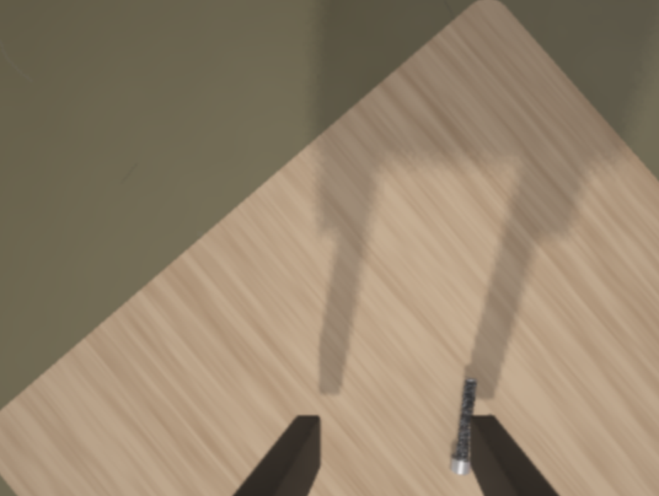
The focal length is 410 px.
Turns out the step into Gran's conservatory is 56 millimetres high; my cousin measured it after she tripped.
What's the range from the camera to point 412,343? Estimated at 174 millimetres.
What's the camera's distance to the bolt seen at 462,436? About 158 millimetres from the camera.
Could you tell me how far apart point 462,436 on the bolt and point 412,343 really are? Approximately 44 millimetres.
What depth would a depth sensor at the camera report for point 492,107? 180 millimetres, roughly.
